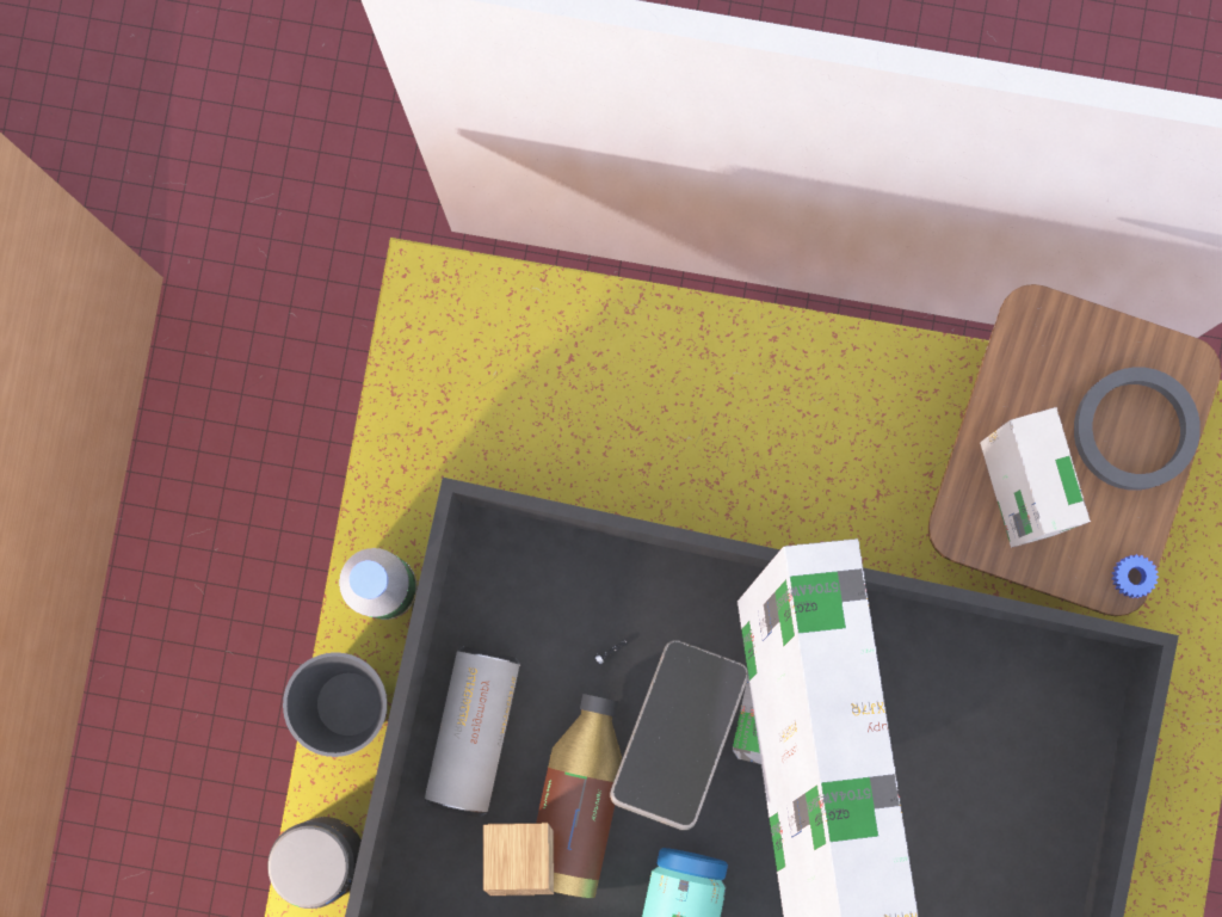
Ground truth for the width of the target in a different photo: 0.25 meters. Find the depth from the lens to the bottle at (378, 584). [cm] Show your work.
Real span ≈ 5.3 cm
Edges: (363, 613), (393, 554)
Span in pixels = sqrt((393 - 363)^2 + (613 - 554)^2) = 66 px
Focal length ≈ 2630 px
Distance = focal length * real span / span in pixels = 2630 * 5.3 / 66 = 211.2 cm
